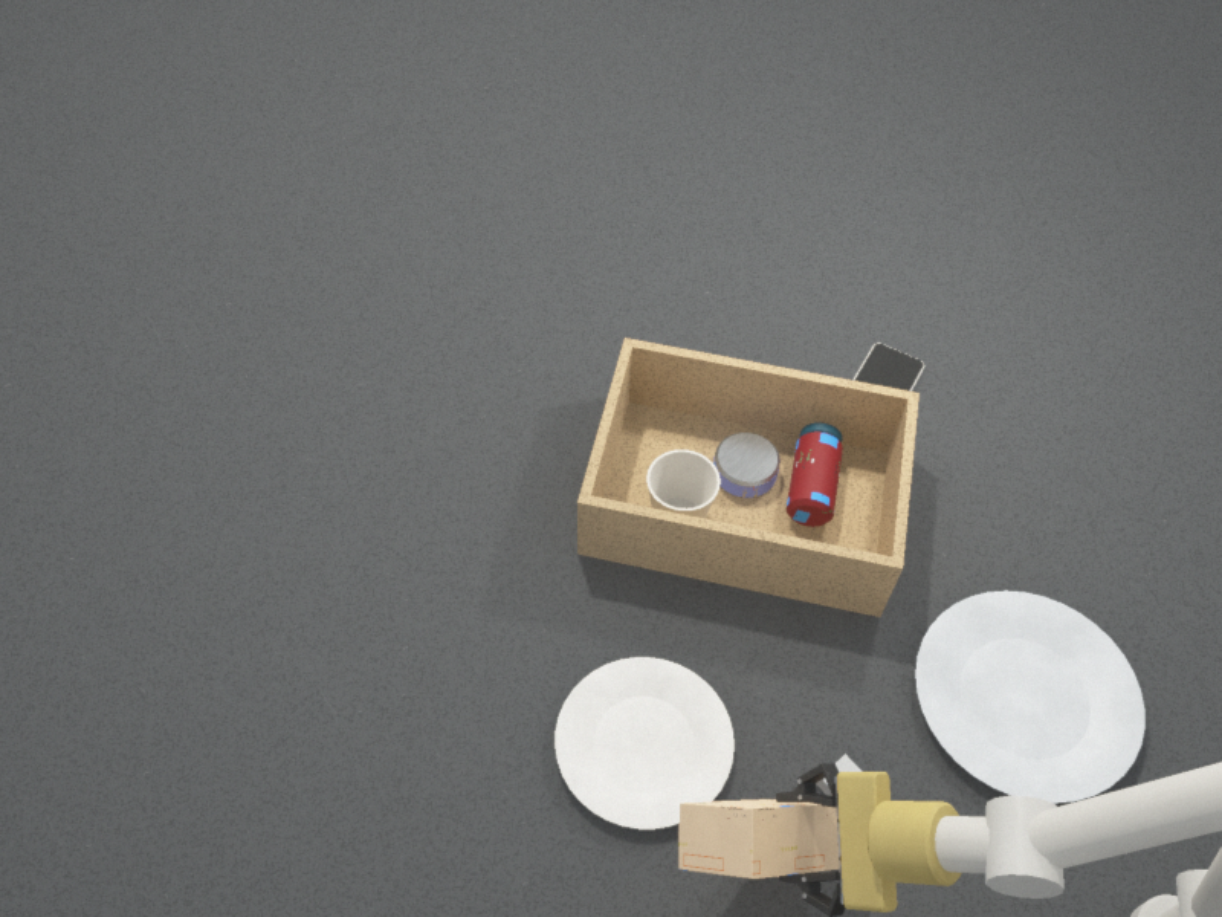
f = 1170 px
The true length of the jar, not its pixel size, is 0.14 m.
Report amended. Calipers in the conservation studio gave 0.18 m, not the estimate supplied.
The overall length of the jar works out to 0.18 m.
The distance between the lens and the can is 1.97 m.
